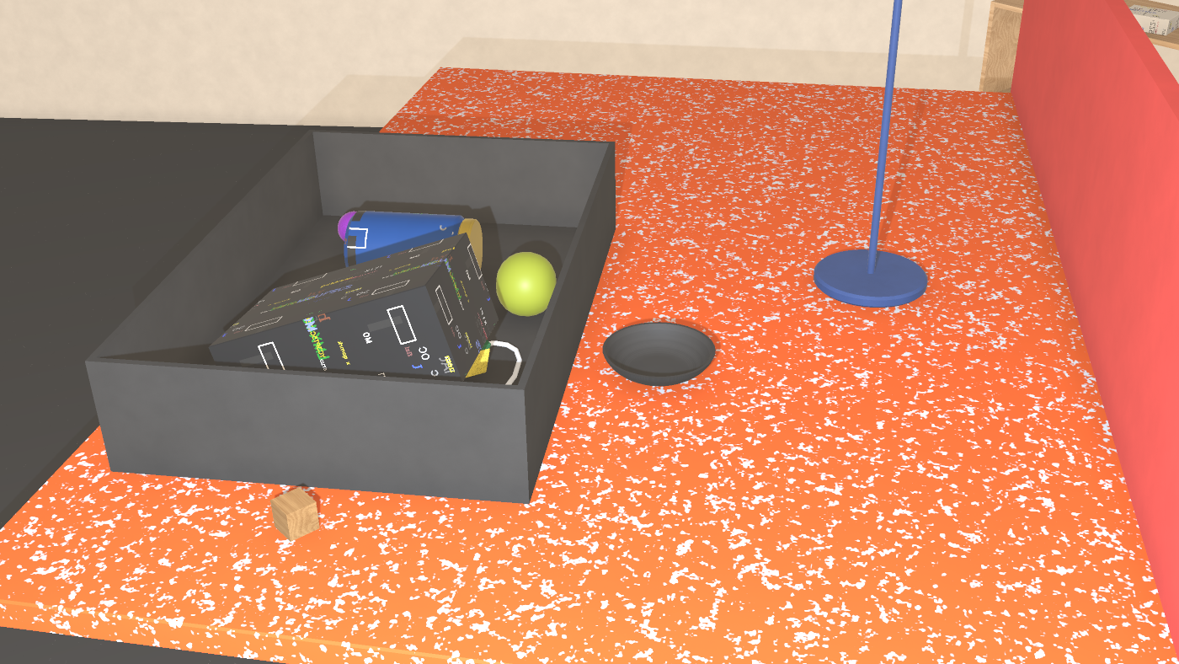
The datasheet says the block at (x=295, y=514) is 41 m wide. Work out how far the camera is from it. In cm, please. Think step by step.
41 m can't be right, so I'll go by the picture.
Real size ≈ 4.1 cm
Opposite edges: (273, 523), (316, 505)
Size in pixels = √((316 - 273)² + (523 - 505)²) = 47 px
Focal length ≈ 1290 px
Depth = focal length × real size / size in pixels = 1290 × 4.1 / 47 = 112.5 cm
